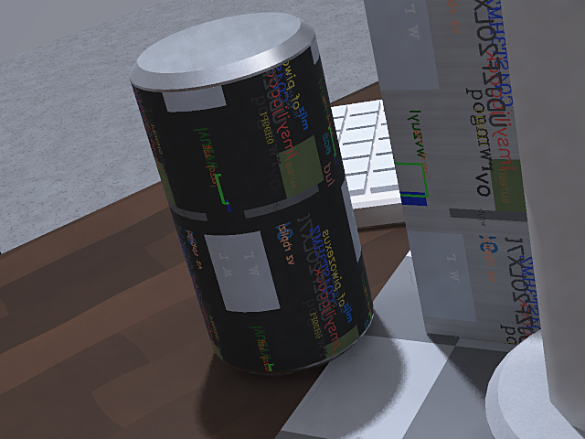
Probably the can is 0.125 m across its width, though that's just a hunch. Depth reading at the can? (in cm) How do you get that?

Physical span: about 6.4 cm
Opposite edges: (173, 222), (344, 169)
Apparent span = sqrt((344 - 173)^2 + (222 - 169)^2) = 179 px
Focal length: about 980 px
Distance from the camera = focal length * physical span / apparent span = 980 * 6.4 / 179 = 35.0 cm
